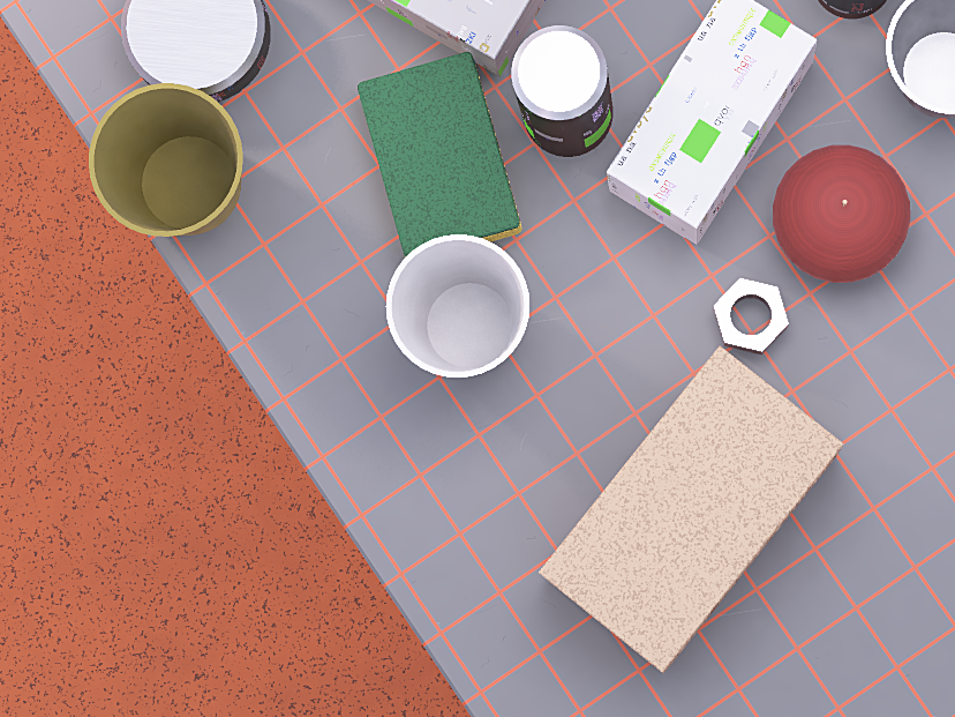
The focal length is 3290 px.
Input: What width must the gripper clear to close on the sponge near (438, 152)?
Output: Somewhere near 0.07 m.
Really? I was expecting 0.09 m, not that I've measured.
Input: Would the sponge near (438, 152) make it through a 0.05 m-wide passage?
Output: no
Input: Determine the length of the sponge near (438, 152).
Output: I'd put the sponge near (438, 152) at 0.1 m.
